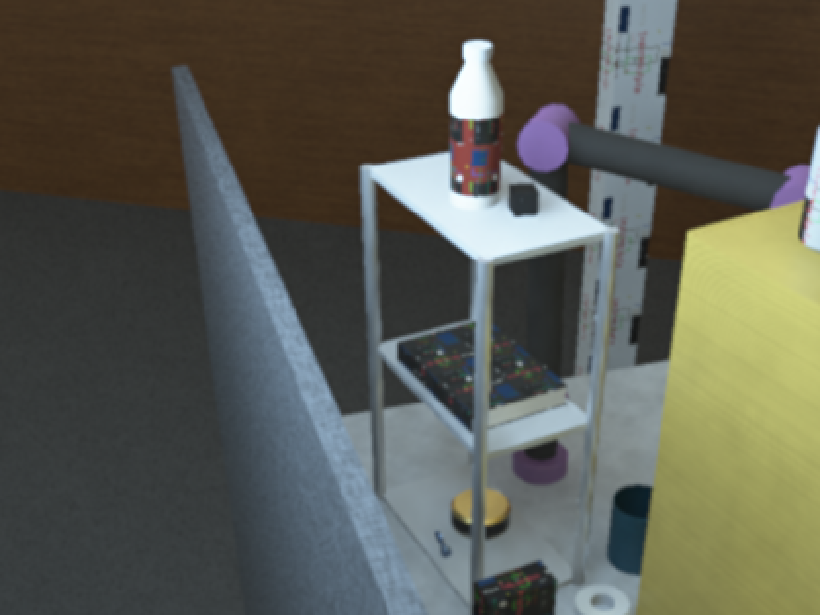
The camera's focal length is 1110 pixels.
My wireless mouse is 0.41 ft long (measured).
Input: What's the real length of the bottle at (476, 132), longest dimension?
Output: About 0.6 ft.
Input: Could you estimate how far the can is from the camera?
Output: About 5.1 ft.
